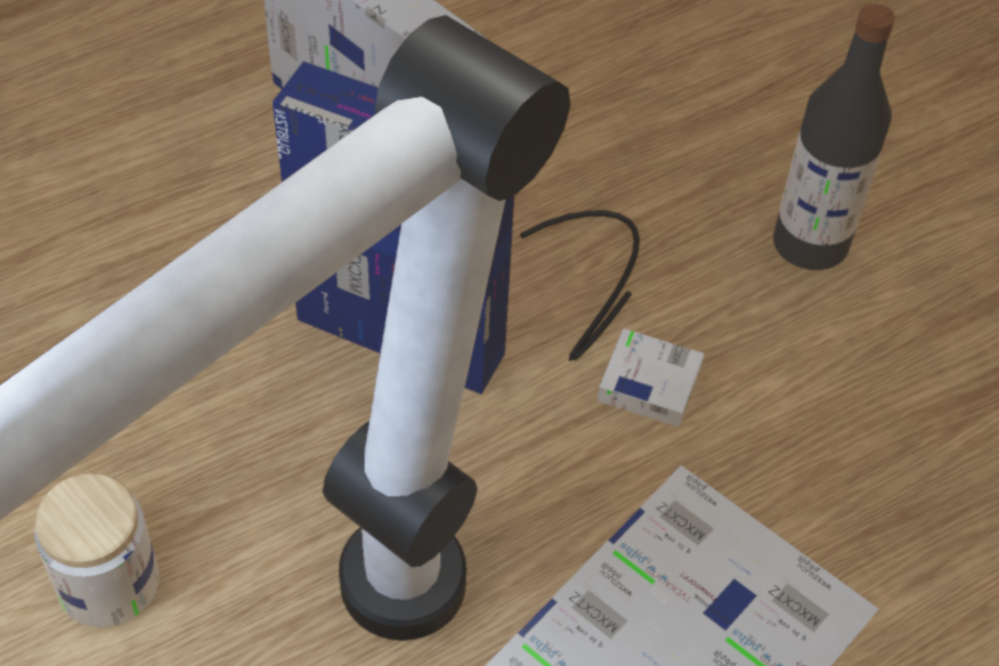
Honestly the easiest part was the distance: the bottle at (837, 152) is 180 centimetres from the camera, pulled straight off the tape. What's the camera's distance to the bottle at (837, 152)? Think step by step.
Distance ≈ 180.0 cm (given)
So the depth is 180.0 cm.
